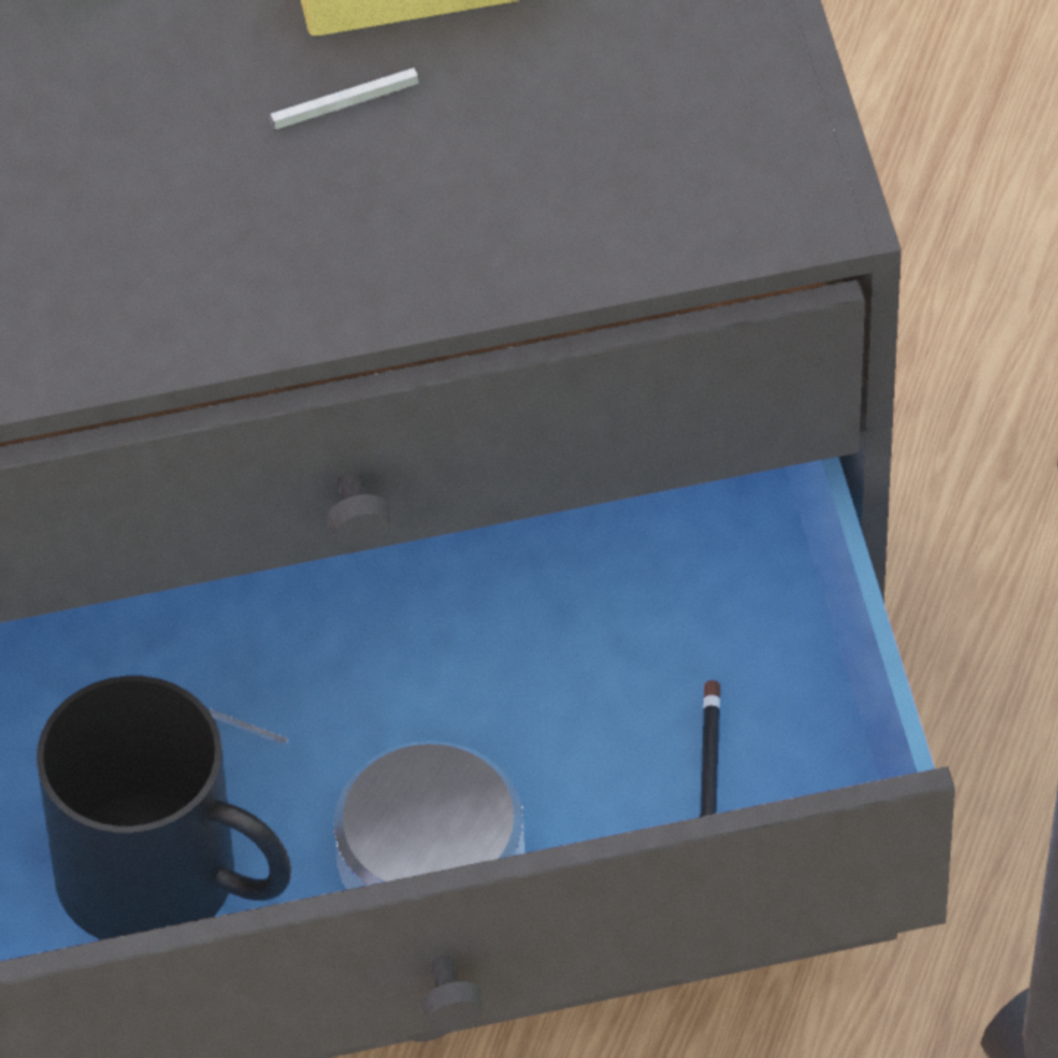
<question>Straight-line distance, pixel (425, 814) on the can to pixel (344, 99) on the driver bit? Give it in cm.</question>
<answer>Approximately 33 cm.</answer>
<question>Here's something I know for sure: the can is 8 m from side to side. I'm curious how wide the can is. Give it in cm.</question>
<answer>It looks closer to 8 cm, so I'd double-check that 8 m.</answer>
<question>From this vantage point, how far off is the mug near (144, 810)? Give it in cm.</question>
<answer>The mug near (144, 810) sits about 299 cm away.</answer>
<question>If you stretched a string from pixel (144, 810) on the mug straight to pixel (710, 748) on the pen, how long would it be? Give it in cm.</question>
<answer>approx 26 cm</answer>
